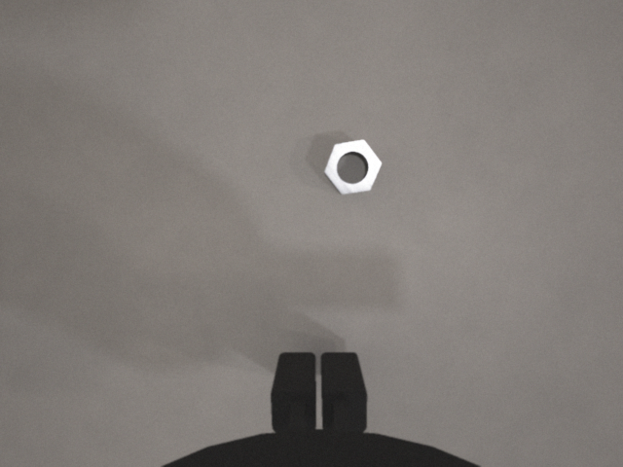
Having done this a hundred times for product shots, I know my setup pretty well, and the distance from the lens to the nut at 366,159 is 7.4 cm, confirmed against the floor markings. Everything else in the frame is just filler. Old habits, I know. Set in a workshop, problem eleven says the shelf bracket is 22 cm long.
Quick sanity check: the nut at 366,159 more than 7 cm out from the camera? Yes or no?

Yes

